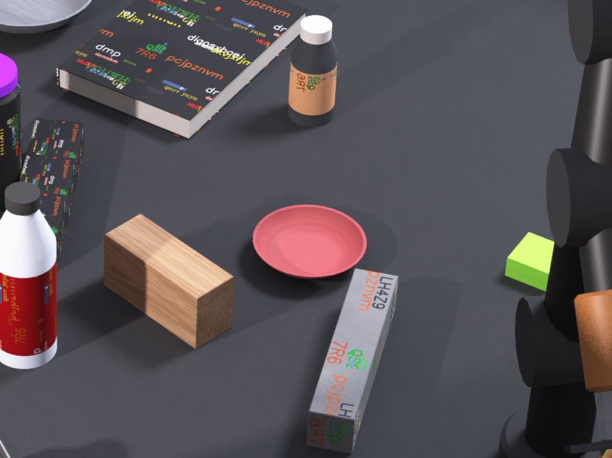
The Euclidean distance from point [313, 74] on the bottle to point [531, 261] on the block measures 0.3 metres.
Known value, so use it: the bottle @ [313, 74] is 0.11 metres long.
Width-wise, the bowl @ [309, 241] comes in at 0.1 metres.
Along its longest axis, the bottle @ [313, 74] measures 0.11 metres.
